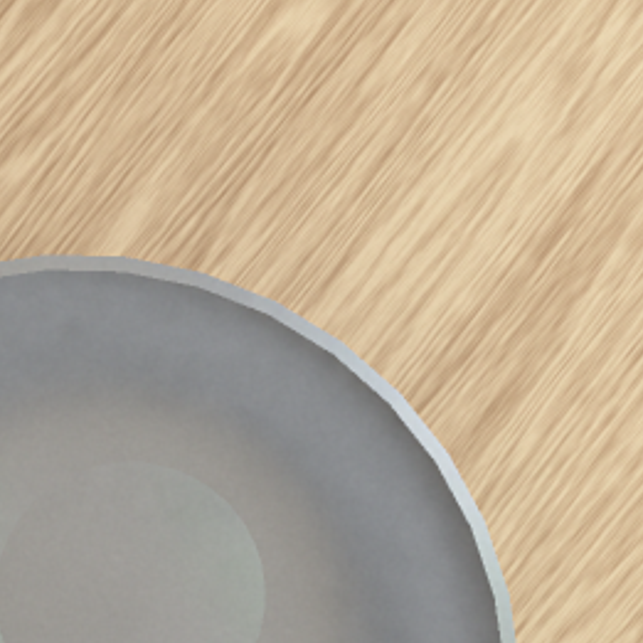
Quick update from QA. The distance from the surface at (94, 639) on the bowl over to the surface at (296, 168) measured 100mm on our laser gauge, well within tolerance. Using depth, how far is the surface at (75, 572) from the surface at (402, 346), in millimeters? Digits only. 78
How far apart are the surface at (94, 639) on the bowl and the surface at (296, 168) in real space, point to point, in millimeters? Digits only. 100
